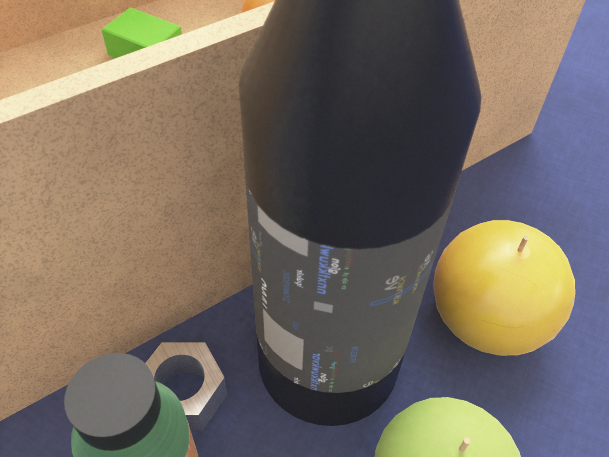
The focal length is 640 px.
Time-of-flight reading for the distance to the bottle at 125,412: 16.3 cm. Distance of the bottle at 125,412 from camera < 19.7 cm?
Yep
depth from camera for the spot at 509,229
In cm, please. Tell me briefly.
It's 24.8 cm away.
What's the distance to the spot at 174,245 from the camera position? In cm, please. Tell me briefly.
The camera is 23.6 cm from the spot at 174,245.
